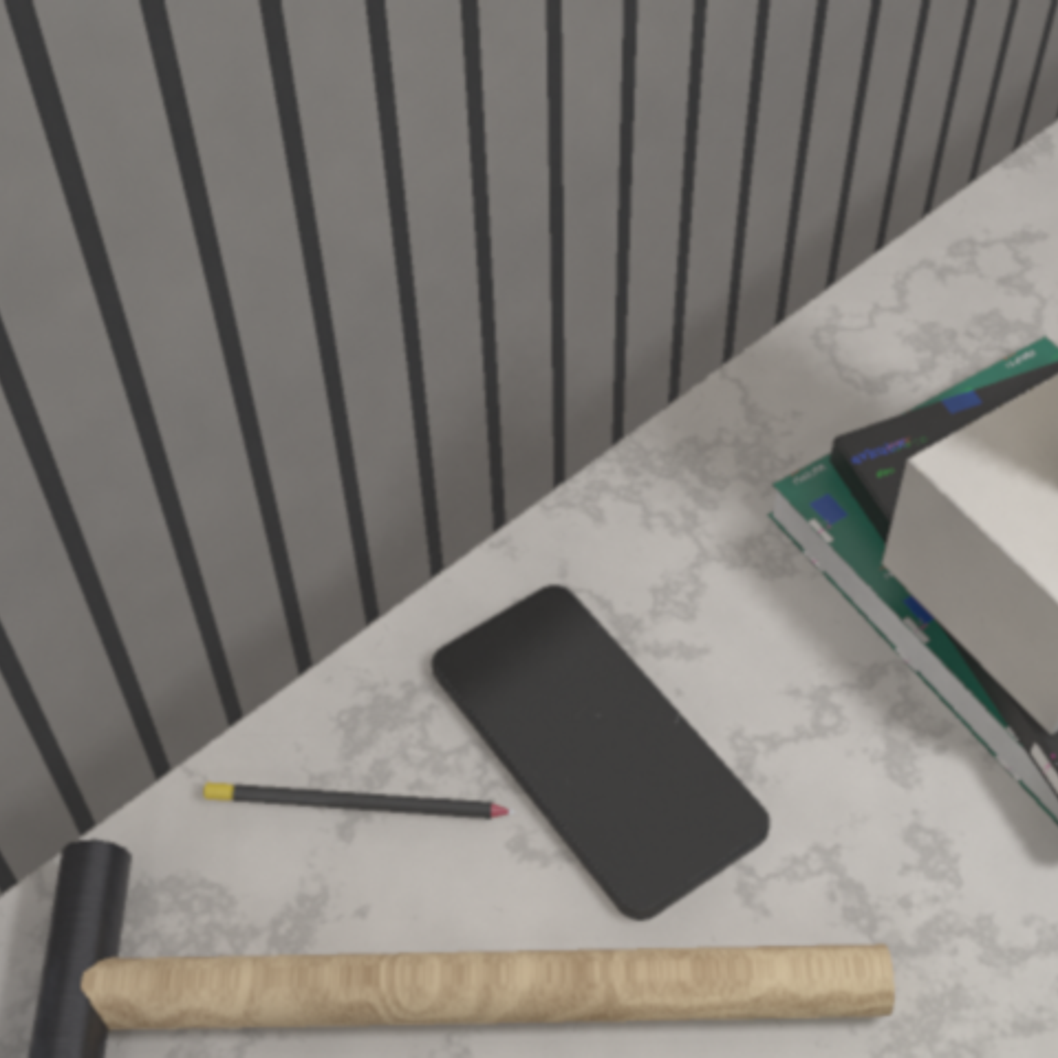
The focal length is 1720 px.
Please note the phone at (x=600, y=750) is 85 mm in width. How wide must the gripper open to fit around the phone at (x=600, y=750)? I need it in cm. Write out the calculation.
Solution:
Real size = 8.5 cm (given)
No estimate is needed, so the answer is 8.5 cm.
